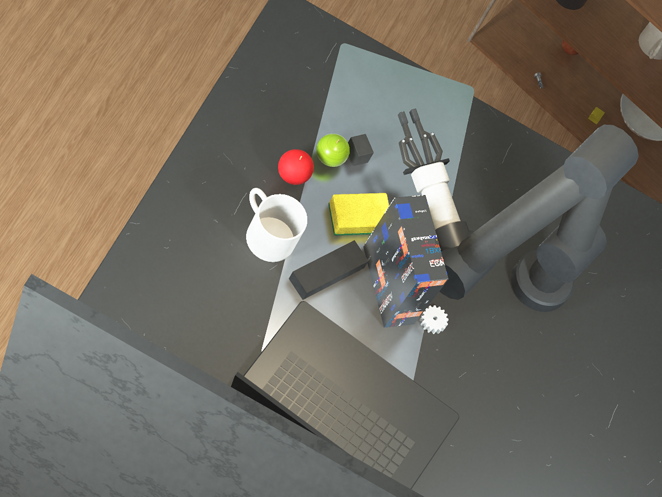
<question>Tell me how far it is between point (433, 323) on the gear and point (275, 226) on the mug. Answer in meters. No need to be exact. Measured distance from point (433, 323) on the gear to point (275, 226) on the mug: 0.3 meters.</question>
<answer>0.3 meters</answer>
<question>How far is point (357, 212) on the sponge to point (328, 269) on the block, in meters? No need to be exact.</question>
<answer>0.1 meters</answer>
